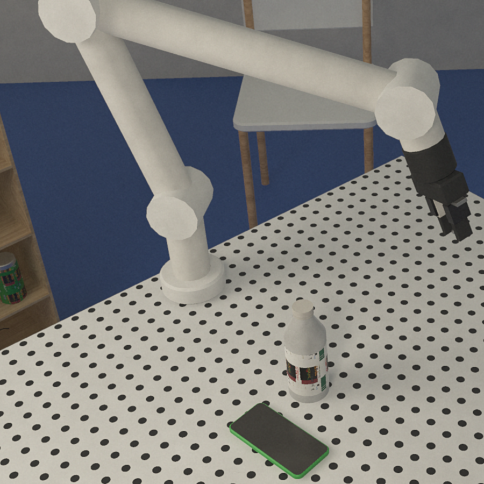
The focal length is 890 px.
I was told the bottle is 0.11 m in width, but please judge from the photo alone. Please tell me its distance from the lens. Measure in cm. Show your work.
Real span ≈ 5.9 cm
Endpoints: (285, 352), (326, 350)
Apparent span = √((326 − 285)² + (352 − 350)²) = 41 px
Depth = focal length × real span ÷ apparent span = 890 × 5.9 ÷ 41 = 128.1 cm
